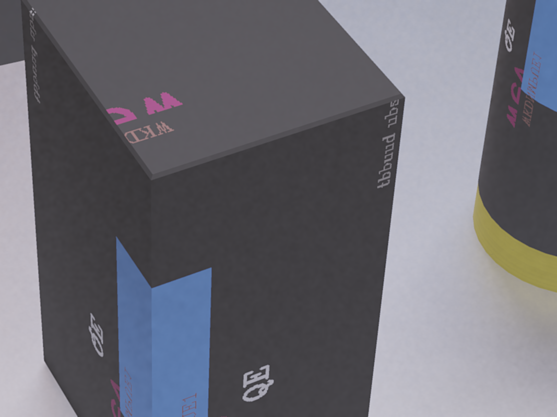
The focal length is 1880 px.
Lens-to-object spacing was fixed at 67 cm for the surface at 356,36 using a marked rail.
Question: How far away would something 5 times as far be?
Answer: 335 cm

